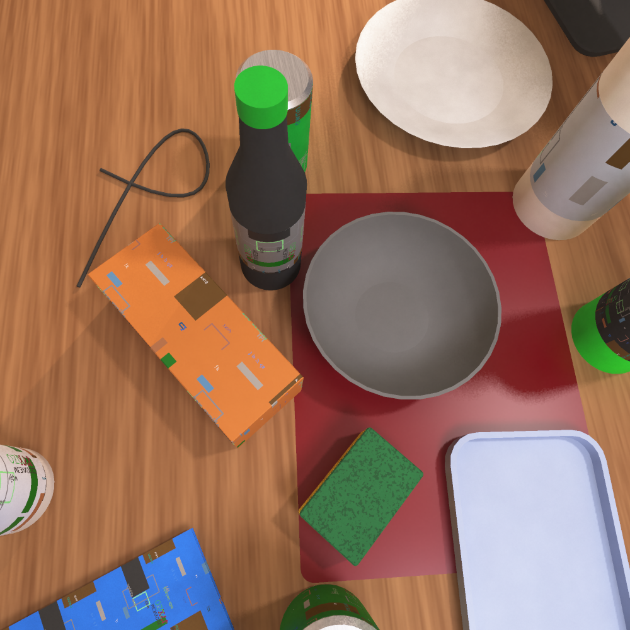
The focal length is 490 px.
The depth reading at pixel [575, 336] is 48.1 cm.
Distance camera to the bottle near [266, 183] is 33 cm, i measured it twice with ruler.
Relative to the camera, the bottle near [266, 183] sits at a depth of 33 cm.
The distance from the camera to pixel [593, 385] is 47.3 cm.
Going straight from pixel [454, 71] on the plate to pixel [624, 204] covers 24.6 cm.
